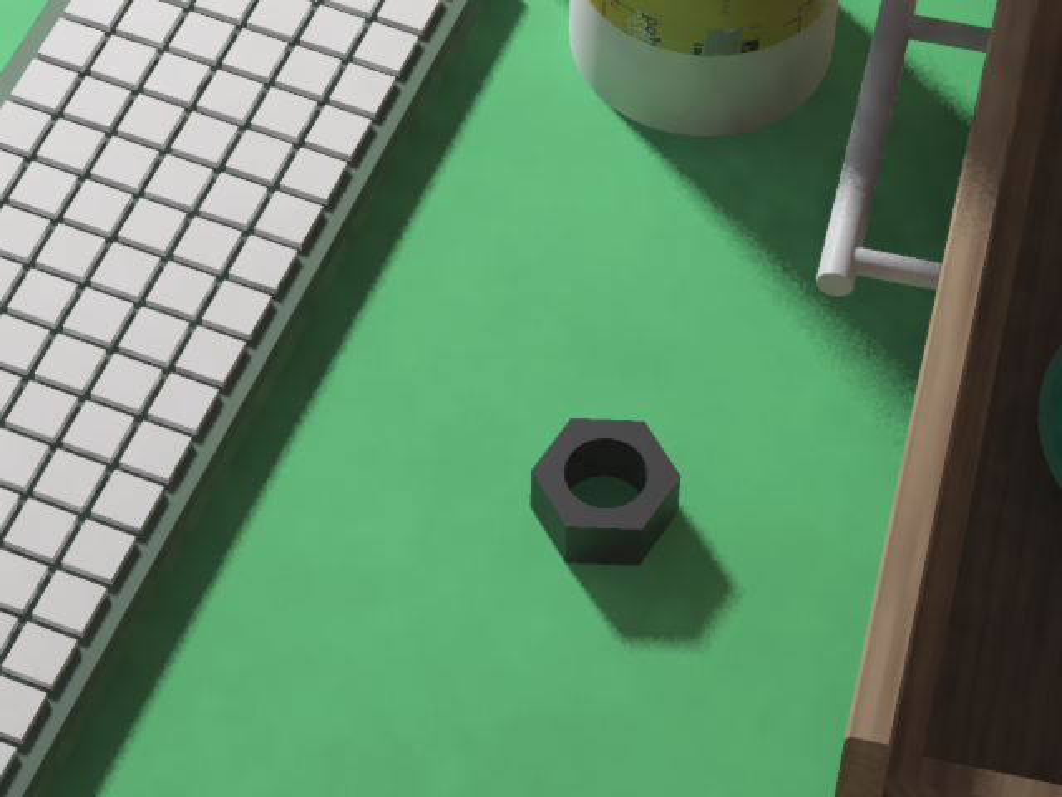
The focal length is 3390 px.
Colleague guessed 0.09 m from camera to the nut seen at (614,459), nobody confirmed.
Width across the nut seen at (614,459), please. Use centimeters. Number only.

4.3

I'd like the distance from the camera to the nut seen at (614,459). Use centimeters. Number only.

101.9

